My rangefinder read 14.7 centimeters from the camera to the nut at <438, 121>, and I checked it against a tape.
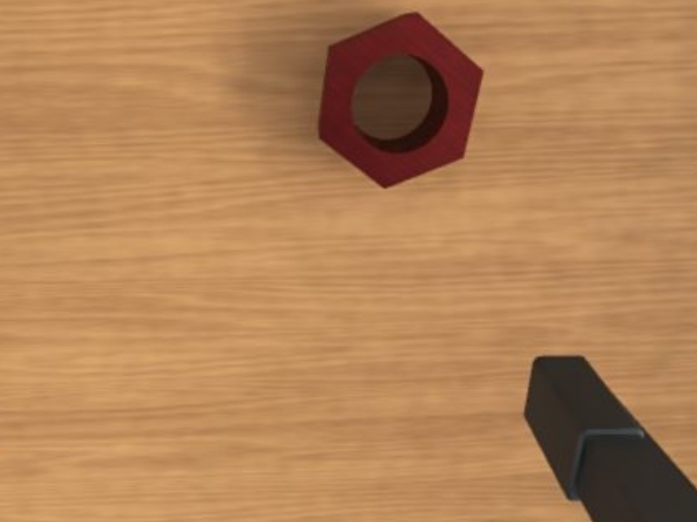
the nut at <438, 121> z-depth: 14.7 centimeters
